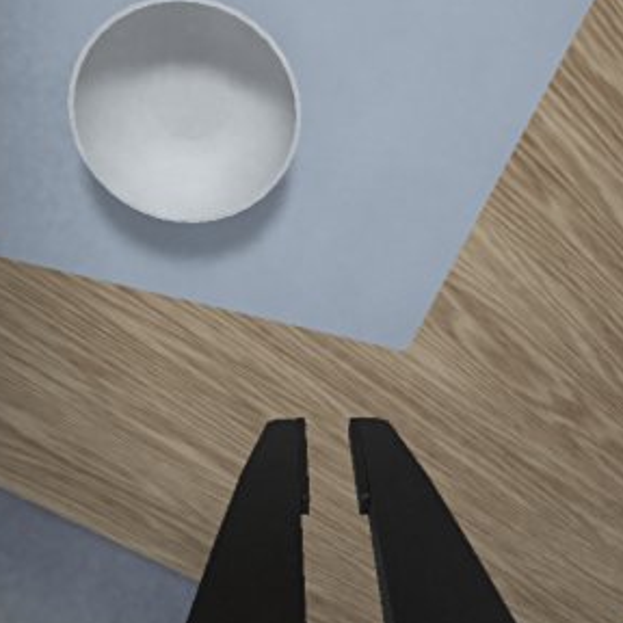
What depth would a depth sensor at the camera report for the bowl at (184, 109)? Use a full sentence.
The distance from the camera to the bowl at (184, 109) is 37.3 cm.
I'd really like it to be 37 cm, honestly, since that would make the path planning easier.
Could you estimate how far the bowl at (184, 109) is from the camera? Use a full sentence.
The depth at the bowl at (184, 109) is 37.3 cm.
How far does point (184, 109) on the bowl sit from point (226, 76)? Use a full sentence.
The distance from point (184, 109) on the bowl to point (226, 76) is 3.5 cm.
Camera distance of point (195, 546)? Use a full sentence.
The z-distance from the camera to point (195, 546) is 64.7 cm.
